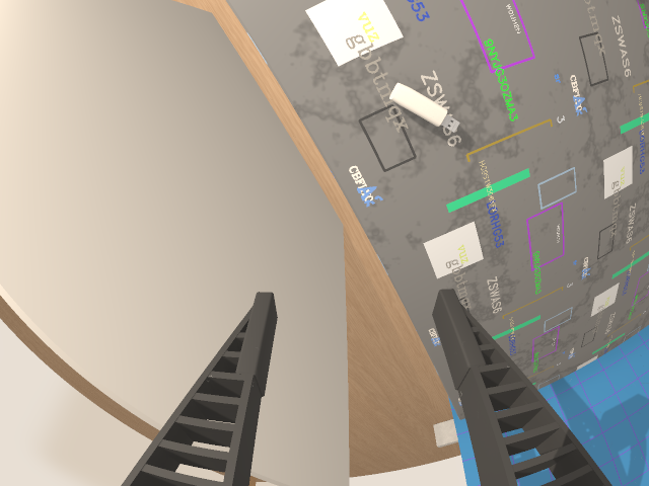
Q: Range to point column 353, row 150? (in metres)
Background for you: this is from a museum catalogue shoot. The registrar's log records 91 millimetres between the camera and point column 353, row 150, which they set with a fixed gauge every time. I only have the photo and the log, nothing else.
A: 0.091 m.
